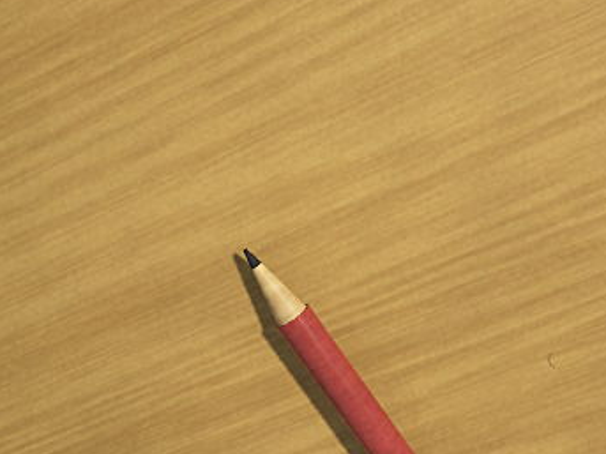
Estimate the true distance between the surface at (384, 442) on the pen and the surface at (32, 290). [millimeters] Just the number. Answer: 105
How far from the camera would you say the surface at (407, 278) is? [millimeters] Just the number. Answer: 217
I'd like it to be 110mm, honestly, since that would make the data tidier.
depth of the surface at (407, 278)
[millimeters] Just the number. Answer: 217
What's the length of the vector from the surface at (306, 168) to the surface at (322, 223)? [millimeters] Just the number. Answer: 15
